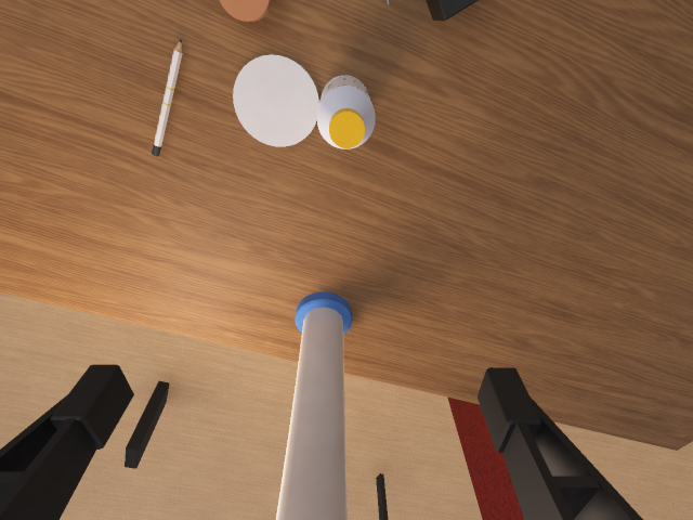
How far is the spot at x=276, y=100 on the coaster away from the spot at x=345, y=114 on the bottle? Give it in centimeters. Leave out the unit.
14
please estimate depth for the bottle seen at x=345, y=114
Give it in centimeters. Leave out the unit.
28.9
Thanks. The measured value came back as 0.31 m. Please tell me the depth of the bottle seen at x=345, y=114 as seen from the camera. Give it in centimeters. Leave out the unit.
31
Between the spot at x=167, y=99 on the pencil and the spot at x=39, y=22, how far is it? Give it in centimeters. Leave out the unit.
13.9
